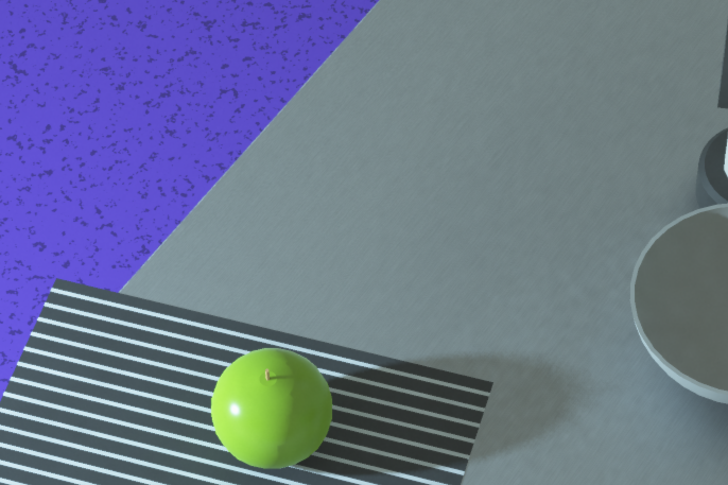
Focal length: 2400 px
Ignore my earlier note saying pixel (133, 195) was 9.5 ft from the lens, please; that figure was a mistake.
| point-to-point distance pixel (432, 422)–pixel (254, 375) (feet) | 0.5 |
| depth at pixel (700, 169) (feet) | 5.6 |
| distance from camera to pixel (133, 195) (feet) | 8.9 |
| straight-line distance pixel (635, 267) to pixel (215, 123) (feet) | 3.9 |
